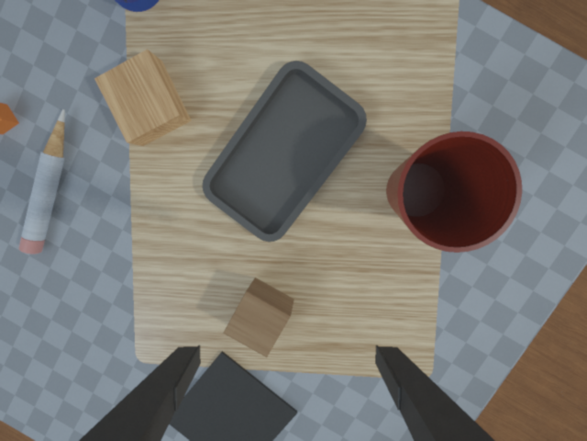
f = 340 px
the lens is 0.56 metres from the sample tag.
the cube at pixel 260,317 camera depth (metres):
0.26
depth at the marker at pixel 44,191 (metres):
0.29
